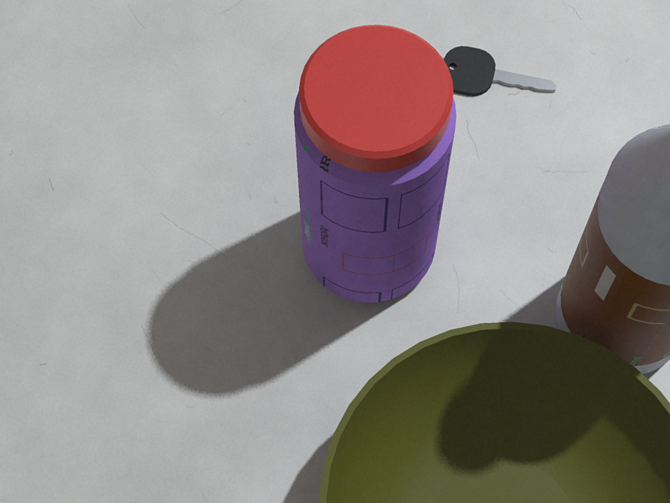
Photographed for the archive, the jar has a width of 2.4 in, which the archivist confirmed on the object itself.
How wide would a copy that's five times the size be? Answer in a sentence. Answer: It works out to 12 in.
